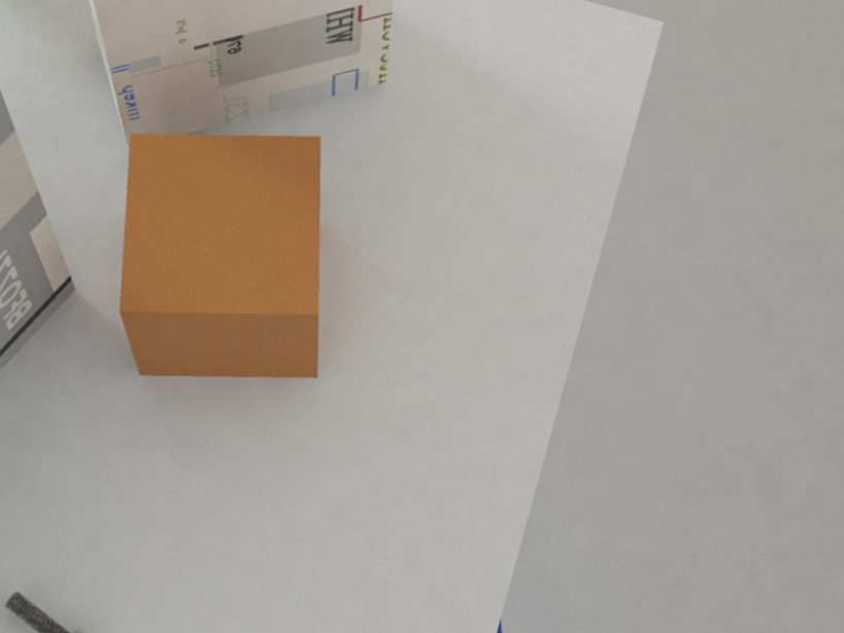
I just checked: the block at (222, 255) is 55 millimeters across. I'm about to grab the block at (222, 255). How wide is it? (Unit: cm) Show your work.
Real span = 5.5 cm (as stated)
There's nothing to calculate: the width is 5.5 cm.
